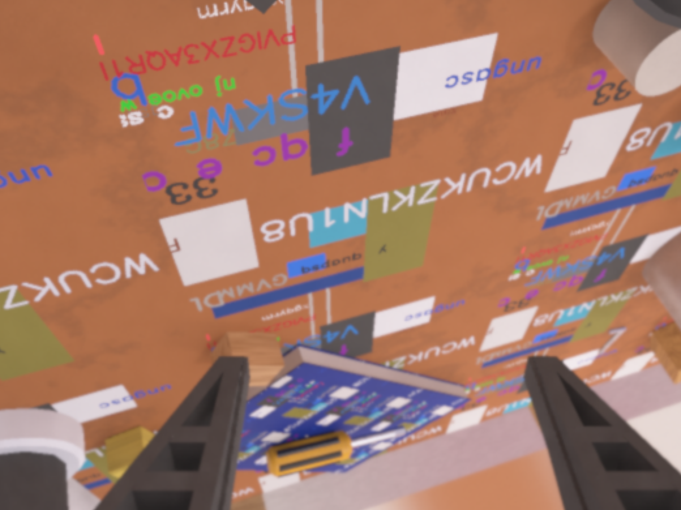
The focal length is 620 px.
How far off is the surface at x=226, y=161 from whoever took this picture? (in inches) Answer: 9.5 inches
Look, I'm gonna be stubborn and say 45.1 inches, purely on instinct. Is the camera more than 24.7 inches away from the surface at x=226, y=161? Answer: No
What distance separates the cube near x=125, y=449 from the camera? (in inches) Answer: 15.8 inches
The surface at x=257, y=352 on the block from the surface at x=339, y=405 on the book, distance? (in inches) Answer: 4.9 inches
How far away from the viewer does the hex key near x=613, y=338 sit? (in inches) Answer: 22.2 inches
